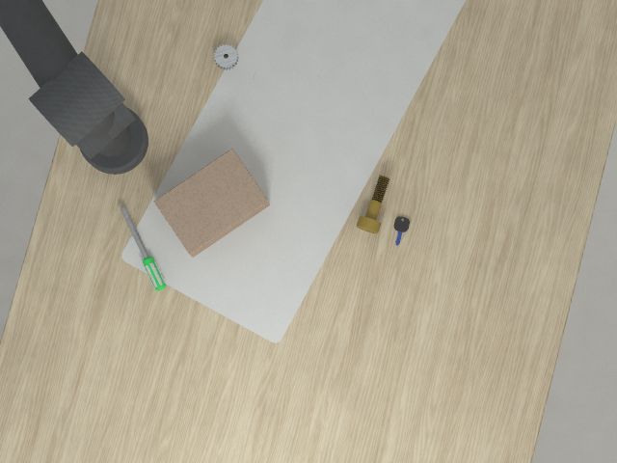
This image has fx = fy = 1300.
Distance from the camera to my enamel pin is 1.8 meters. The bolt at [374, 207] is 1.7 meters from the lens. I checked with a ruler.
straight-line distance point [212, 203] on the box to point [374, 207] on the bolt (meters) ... 0.2
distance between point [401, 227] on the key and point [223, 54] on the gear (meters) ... 0.3
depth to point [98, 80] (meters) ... 1.3
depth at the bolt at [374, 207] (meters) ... 1.7
